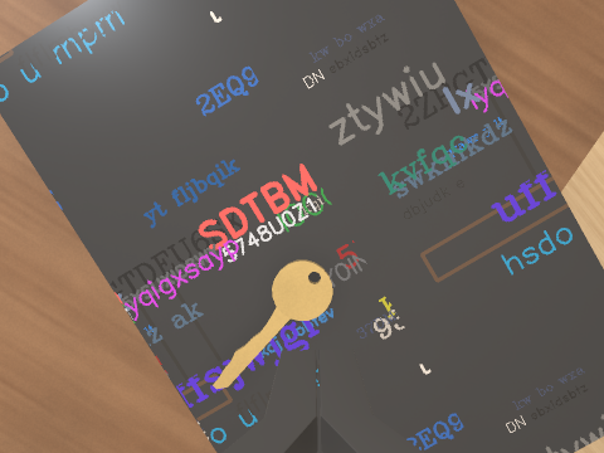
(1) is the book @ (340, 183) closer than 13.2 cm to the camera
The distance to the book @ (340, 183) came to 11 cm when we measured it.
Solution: yes
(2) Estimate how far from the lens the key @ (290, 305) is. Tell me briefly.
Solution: Depth: 11.1 cm.
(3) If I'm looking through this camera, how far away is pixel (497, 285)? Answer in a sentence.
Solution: It's 11 cm away.
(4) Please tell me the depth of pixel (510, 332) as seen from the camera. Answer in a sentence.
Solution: The camera is 11.1 cm from pixel (510, 332).
